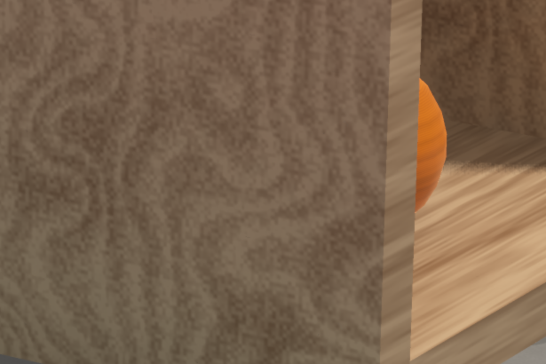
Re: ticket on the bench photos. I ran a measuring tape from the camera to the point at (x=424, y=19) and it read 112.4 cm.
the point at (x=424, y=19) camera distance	112.4 cm
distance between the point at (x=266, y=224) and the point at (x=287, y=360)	3.2 cm
